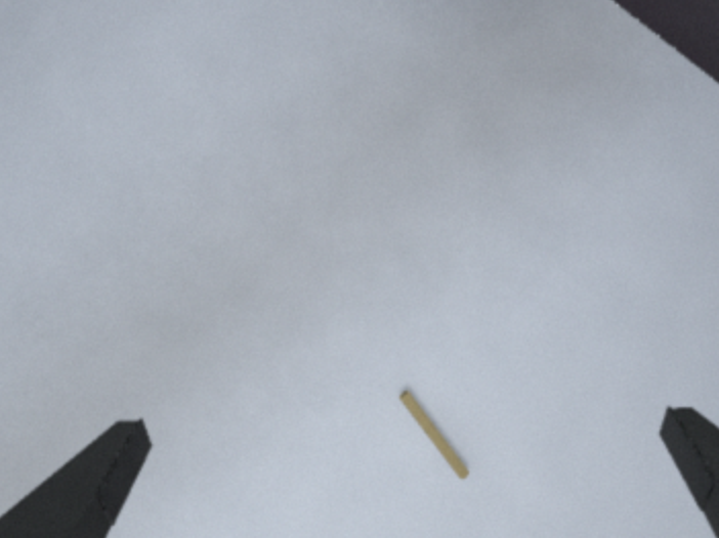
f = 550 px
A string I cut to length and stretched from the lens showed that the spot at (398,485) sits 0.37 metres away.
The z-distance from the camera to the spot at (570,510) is 0.381 metres.
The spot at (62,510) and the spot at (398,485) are 0.287 metres apart.
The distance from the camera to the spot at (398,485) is 0.37 metres.
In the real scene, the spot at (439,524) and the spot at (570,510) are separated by 0.096 metres, point to point.
